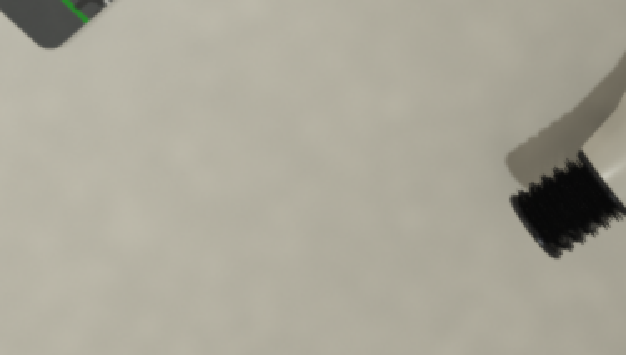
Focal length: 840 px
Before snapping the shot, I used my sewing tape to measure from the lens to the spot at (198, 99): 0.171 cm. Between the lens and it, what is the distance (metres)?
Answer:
I think there's been a mix-up: it looks like 0.171 metres, not 0.171 cm.
